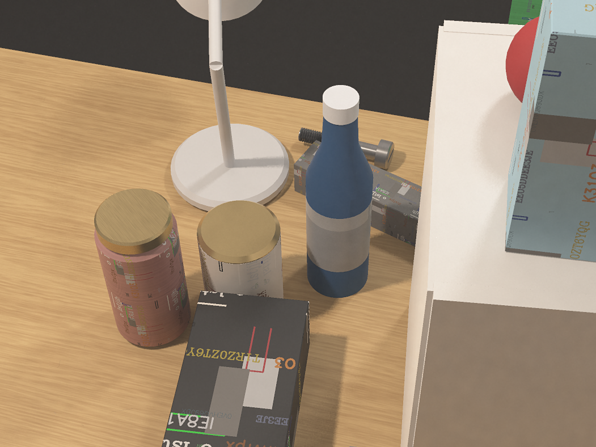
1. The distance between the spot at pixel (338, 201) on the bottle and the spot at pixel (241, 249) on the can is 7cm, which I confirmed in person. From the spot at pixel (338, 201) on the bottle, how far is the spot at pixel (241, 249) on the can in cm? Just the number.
7
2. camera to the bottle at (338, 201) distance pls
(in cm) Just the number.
65.6
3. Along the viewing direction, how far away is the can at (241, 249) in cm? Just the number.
65.8
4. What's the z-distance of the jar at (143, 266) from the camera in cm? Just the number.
63.9
